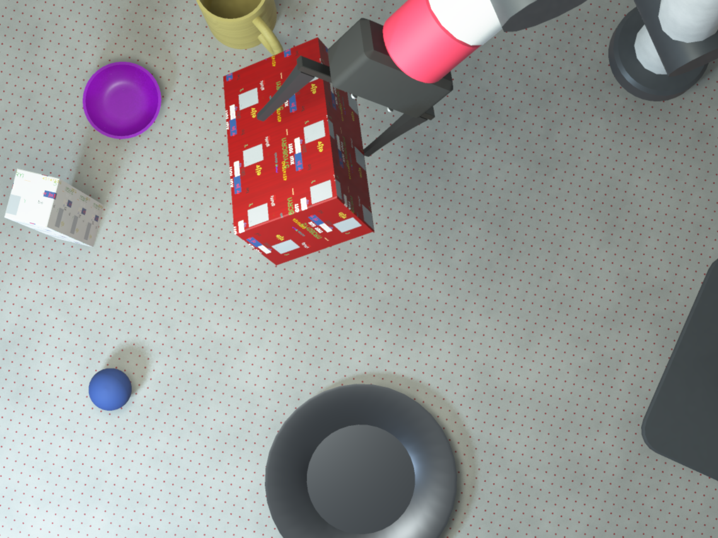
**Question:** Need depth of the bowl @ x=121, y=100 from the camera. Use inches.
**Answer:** Roughly 49.6 in.

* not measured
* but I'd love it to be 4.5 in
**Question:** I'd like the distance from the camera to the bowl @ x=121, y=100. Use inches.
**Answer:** Roughly 49.6 in.

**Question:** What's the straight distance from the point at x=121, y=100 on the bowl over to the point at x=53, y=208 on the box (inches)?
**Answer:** Roughly 8.6 in.

